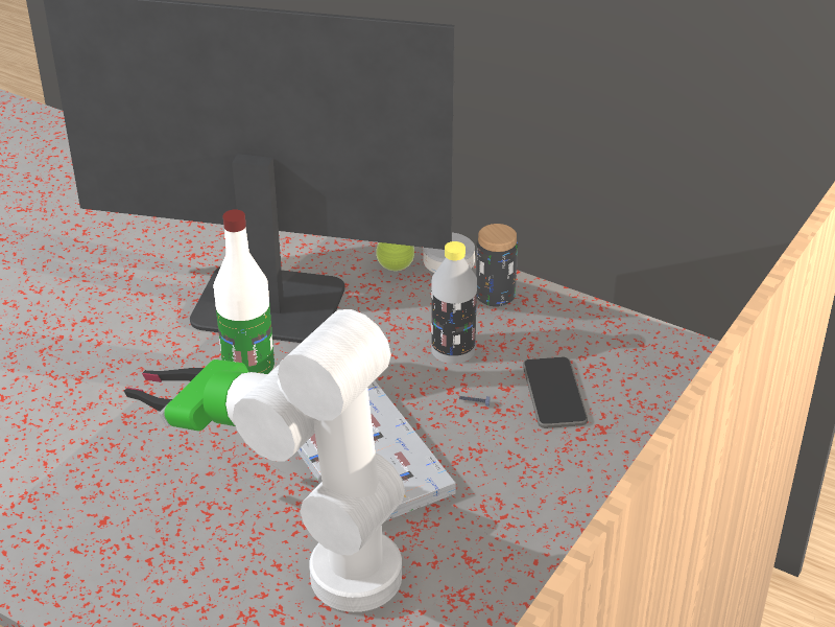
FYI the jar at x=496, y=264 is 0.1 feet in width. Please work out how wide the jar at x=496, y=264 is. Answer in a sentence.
The jar at x=496, y=264 measures 0.1 feet across.
